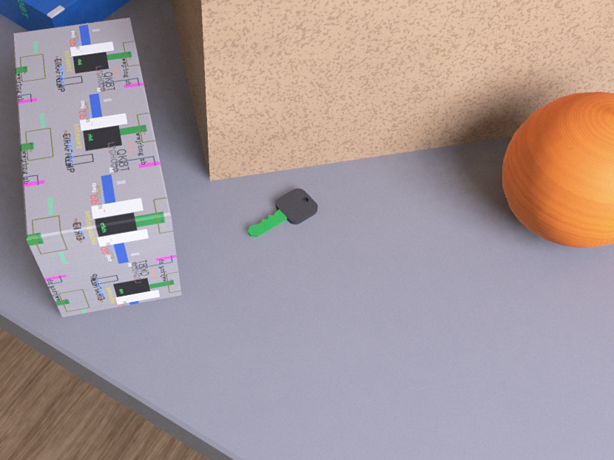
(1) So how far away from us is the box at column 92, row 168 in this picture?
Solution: 30 cm
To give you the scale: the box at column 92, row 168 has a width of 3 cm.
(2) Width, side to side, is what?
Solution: 3 cm
